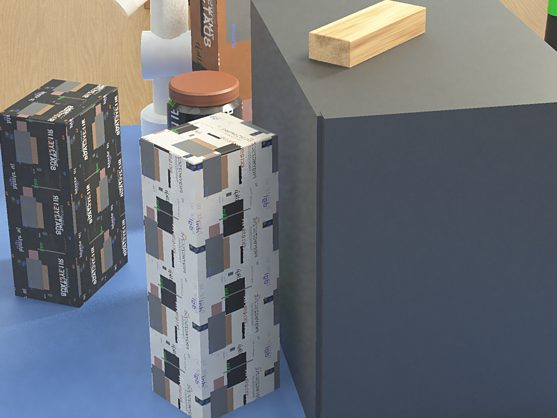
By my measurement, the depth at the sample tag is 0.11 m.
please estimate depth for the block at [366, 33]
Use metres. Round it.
0.99
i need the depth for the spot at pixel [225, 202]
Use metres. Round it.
0.97
